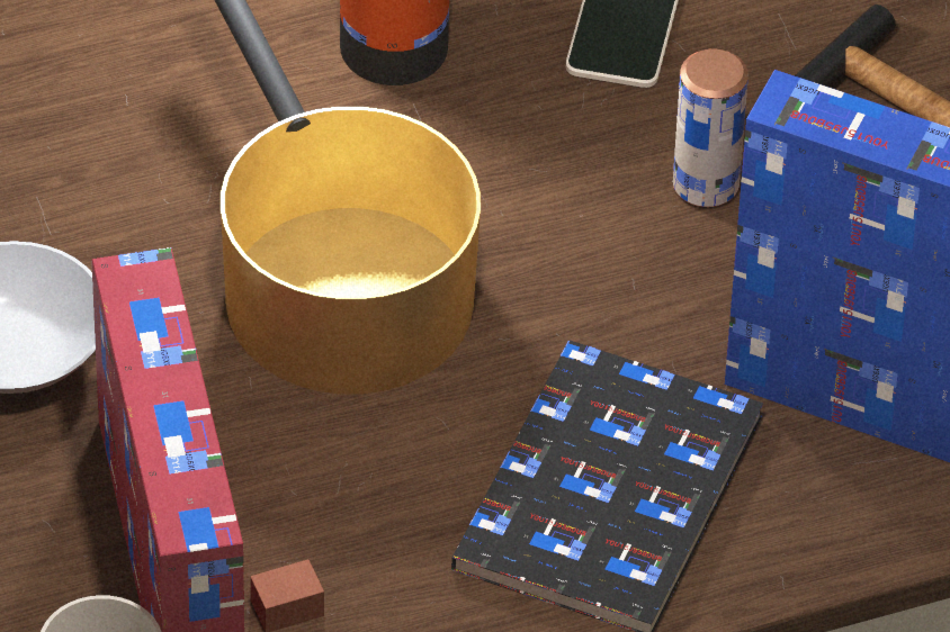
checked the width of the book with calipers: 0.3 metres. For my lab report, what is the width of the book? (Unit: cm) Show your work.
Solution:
Real size ≈ 30.0 cm, as given
No estimate is needed, so the answer is 30.0 cm.
